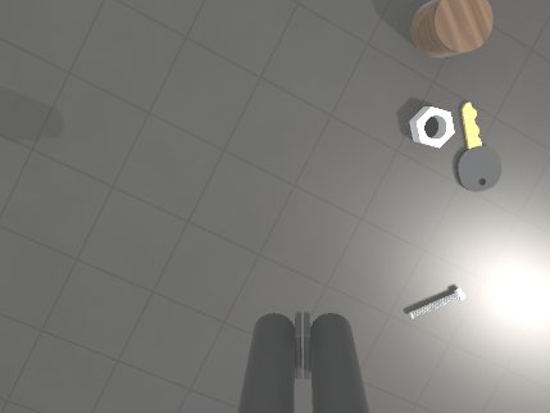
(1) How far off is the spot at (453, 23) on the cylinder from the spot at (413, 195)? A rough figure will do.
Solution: 0.09 m
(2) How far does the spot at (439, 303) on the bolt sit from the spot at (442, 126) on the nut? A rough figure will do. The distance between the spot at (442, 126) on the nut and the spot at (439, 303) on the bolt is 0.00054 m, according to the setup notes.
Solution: About 0.1 m, going by the photo. Is 0.00054 m a typo?
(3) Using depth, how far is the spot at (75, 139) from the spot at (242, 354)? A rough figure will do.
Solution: 0.14 m
